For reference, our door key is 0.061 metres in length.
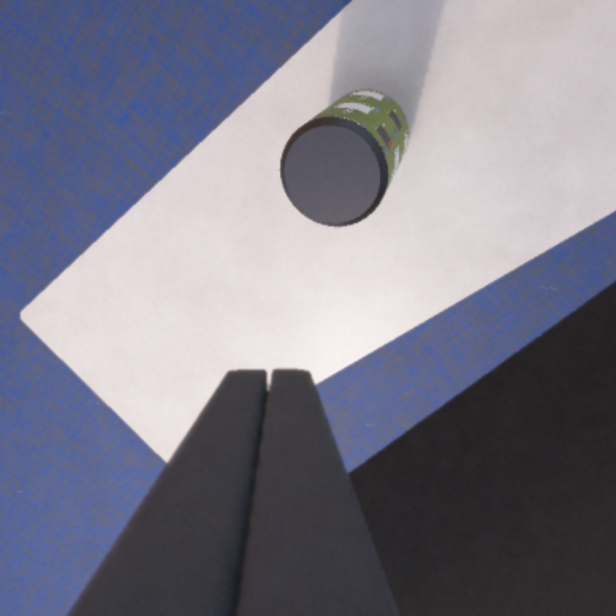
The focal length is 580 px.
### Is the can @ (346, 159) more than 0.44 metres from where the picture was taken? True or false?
false

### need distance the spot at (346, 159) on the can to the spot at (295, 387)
0.257 metres

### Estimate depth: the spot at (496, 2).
0.384 metres

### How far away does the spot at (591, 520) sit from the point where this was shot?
0.694 metres

